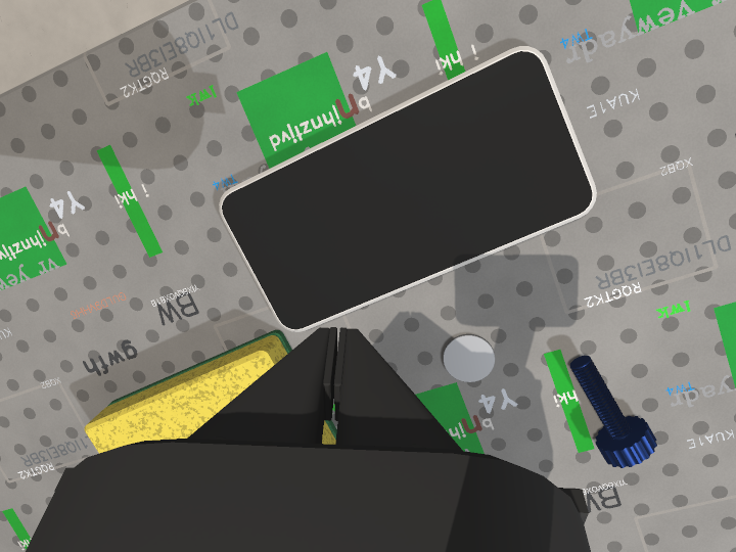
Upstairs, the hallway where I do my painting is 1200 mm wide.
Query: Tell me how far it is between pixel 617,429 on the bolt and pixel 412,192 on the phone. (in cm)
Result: 13.7
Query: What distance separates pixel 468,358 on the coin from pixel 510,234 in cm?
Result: 6.3
